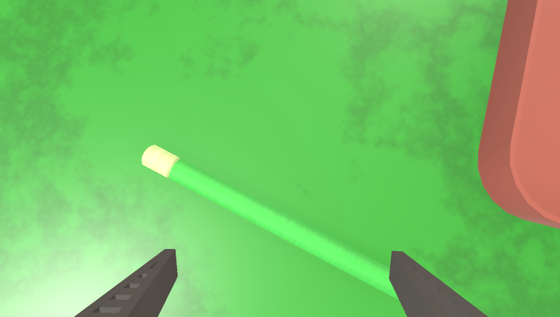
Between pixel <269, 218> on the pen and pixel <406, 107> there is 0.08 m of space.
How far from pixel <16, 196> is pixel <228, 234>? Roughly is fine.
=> 0.1 m
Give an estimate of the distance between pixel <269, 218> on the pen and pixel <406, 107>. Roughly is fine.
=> 0.08 m
